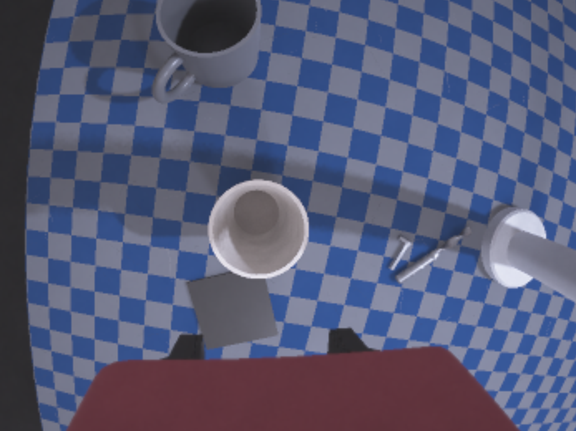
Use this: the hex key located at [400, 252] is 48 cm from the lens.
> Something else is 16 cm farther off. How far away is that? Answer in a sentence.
That comes to 64 cm.
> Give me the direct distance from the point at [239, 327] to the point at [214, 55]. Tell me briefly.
Straight line: 33.9 cm.
